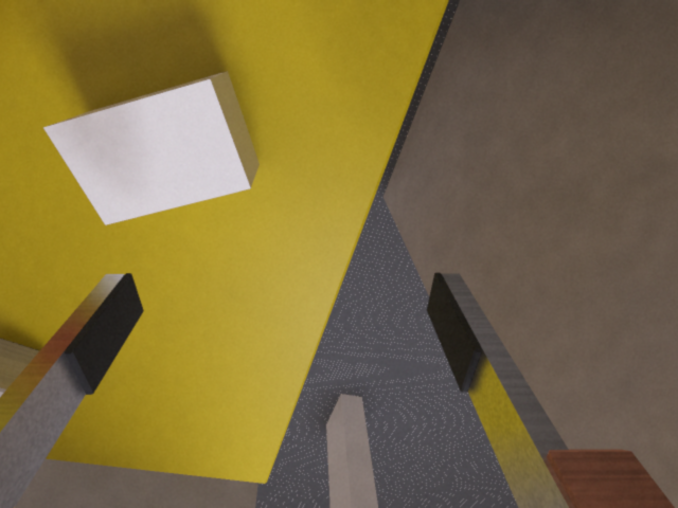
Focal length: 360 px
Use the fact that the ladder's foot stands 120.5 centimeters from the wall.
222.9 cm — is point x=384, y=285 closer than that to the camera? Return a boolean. True
